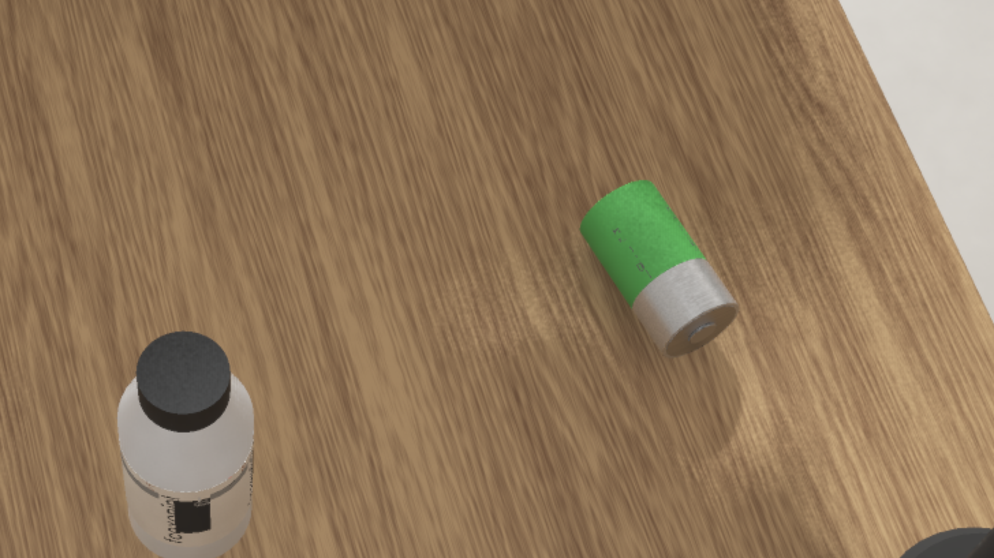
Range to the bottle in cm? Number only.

61.2

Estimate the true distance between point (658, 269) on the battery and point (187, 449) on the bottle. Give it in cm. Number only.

20.6

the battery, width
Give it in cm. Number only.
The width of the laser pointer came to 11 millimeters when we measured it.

3.2

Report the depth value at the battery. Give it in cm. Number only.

70.2

